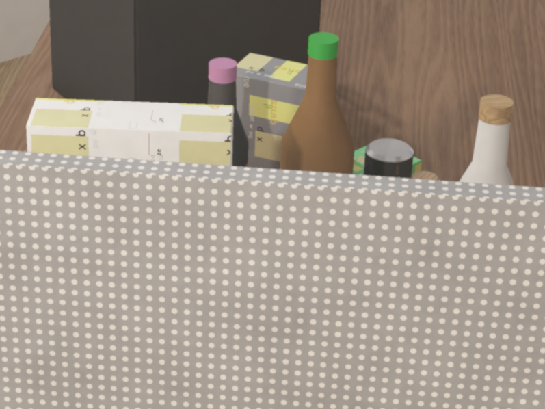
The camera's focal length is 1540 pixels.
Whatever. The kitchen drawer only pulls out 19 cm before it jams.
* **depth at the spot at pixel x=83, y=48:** 200.2 cm.
